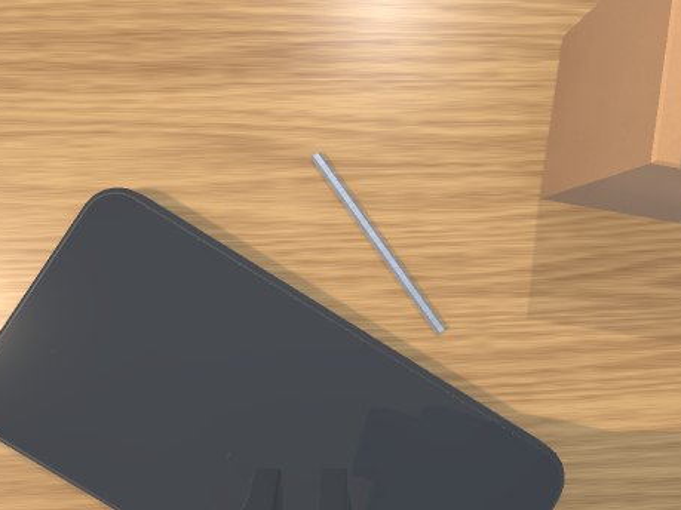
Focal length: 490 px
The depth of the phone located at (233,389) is 13.2 cm.
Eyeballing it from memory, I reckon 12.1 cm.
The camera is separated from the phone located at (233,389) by 13.2 cm.
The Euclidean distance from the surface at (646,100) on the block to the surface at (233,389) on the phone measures 11.9 cm.
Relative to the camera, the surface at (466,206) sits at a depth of 14.5 cm.
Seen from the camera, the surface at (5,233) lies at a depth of 13.9 cm.
